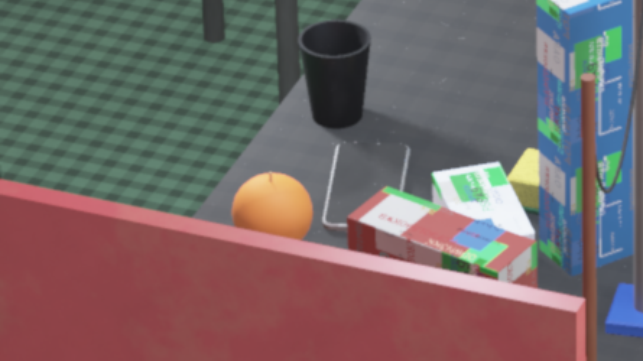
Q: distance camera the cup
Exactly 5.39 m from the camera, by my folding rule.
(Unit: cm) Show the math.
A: Depth ≈ 539.0 cm, as given
There's nothing to calculate: the depth is 539.0 cm.
